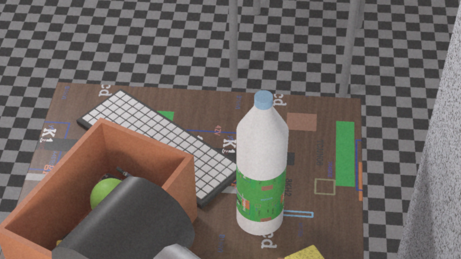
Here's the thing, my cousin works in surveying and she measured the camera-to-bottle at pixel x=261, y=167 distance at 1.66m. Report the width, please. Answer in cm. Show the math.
Depth ≈ 166.0 cm (given)
Opposite edges: (236, 162), (286, 162)
Size in the image = 286 - 236 = 50 px
Focal length ≈ 820 px
Real size = depth × size in the image / focal length = 166.0 × 50 / 820 = 10.1 cm
